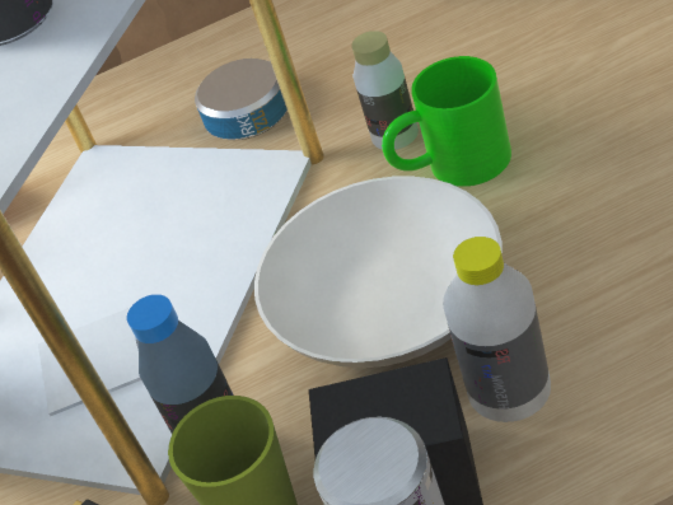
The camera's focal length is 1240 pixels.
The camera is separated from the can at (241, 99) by 112.4cm.
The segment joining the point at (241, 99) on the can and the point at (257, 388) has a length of 31.4cm.
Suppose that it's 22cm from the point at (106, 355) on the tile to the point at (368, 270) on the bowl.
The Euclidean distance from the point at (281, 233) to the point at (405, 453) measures 31.6cm.
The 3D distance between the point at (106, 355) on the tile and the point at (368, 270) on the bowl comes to 22cm.
